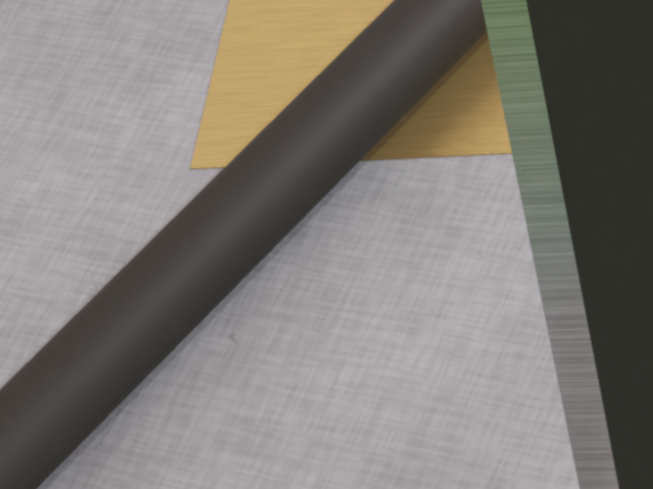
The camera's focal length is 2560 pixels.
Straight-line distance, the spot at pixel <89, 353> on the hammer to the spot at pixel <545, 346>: 115 mm.
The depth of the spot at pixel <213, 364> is 668 mm.
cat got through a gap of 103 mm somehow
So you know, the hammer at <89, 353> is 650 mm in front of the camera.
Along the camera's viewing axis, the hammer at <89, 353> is 650 mm out.
